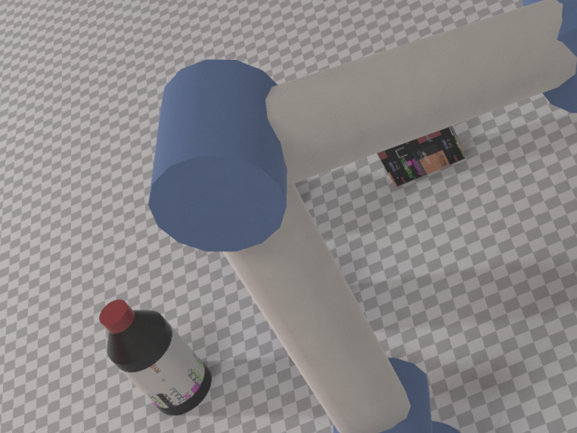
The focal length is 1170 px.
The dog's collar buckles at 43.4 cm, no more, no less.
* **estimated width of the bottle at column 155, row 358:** 6.1 cm
